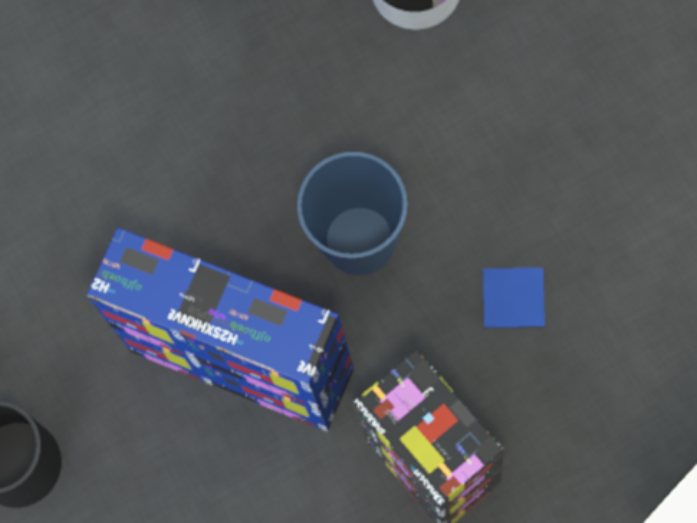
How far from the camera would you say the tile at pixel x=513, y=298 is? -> 1.65 m
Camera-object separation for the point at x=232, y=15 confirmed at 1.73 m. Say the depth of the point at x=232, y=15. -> 1.73 m
